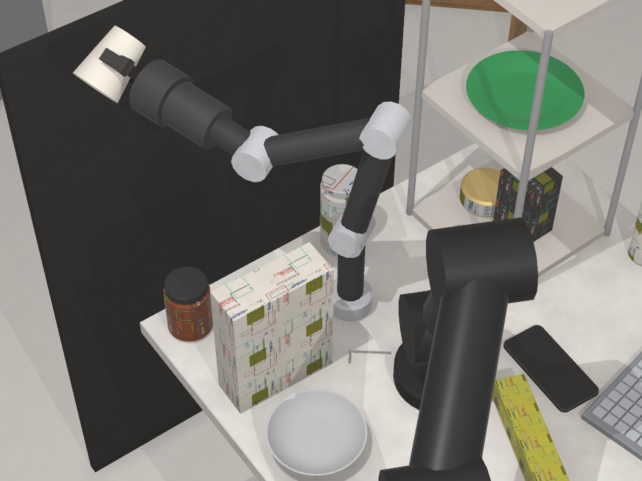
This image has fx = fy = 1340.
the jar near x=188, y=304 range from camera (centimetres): 194
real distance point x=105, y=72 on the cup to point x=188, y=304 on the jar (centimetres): 35
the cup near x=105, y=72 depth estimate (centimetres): 186
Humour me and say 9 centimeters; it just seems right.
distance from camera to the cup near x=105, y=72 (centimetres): 186
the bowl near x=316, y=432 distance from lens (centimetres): 190
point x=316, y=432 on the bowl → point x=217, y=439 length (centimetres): 107
